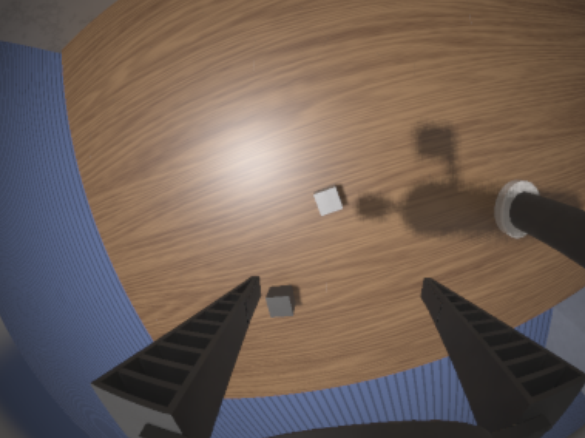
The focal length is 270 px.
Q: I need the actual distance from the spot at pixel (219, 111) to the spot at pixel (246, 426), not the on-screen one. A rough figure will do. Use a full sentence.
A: The Euclidean distance from the spot at pixel (219, 111) to the spot at pixel (246, 426) measures 209 centimetres.
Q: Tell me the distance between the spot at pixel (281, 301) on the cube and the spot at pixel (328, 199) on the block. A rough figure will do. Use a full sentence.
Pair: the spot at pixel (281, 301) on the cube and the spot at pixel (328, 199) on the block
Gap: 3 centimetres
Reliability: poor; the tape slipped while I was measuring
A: The direct distance between the spot at pixel (281, 301) on the cube and the spot at pixel (328, 199) on the block works out to 15 centimetres.
